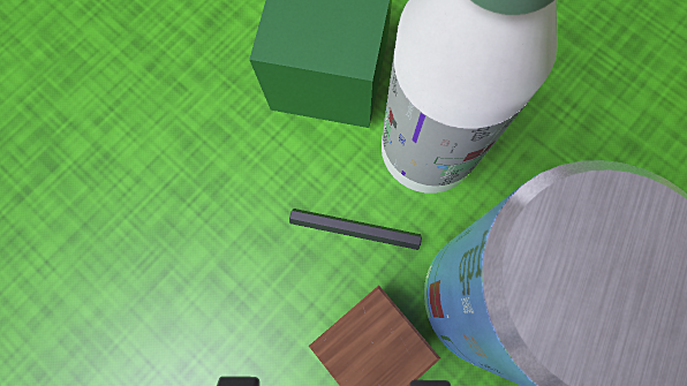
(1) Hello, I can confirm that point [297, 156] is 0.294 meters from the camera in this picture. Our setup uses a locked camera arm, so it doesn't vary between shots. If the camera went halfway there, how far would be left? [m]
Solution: 0.147 meters
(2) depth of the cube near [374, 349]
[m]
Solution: approx. 0.225 meters
